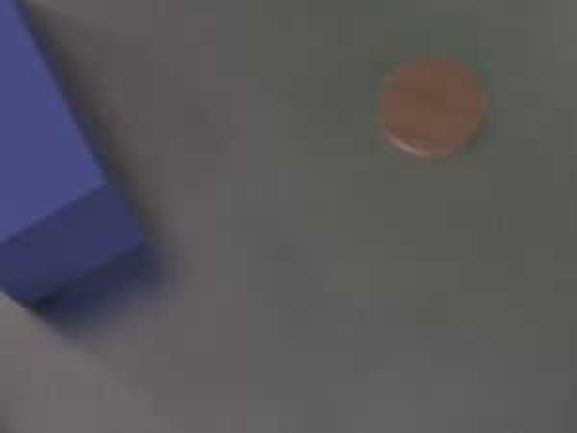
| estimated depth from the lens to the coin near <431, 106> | 0.246 metres |
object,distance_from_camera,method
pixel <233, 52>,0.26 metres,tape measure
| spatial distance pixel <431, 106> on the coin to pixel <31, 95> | 0.091 metres |
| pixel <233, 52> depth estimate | 0.26 metres |
